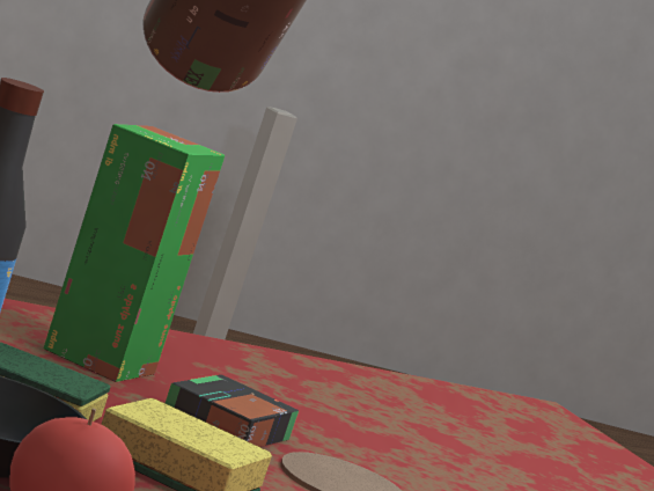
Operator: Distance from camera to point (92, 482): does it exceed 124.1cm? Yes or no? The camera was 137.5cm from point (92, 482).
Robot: yes
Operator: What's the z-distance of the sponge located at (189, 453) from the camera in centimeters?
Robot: 160.1
